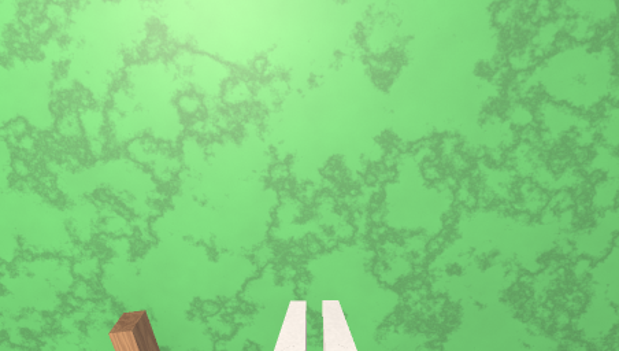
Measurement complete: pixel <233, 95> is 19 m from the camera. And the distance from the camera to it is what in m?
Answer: Roughly 0.288 m. The 19 m figure must have the wrong number or unit.
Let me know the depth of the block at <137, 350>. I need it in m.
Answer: That's 0.351 m.
